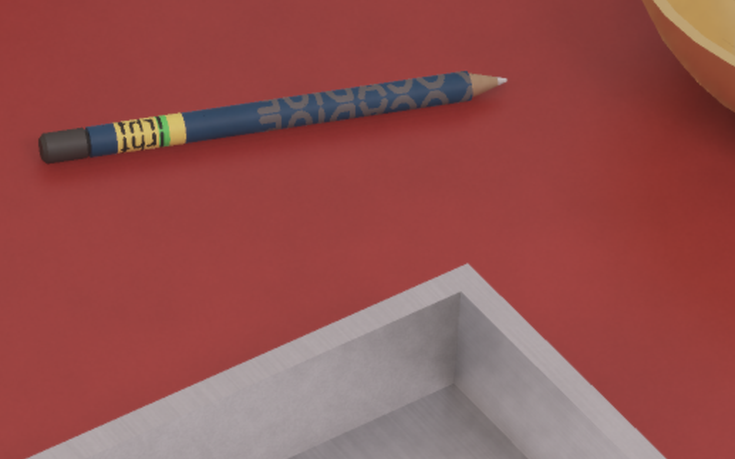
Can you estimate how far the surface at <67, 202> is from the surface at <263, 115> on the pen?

About 5.3 centimetres apart.

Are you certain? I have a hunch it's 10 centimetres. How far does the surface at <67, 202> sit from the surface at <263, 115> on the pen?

I'd say 5.3 centimetres.

